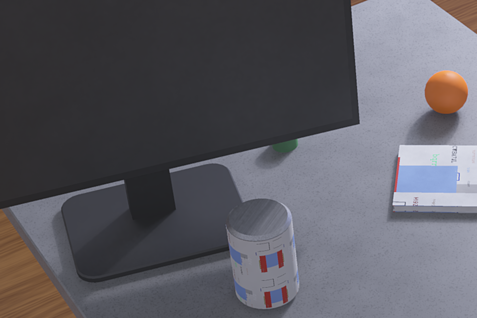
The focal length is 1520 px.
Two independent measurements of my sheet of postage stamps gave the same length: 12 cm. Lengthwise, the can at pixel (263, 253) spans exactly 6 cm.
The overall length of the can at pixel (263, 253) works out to 6 cm.
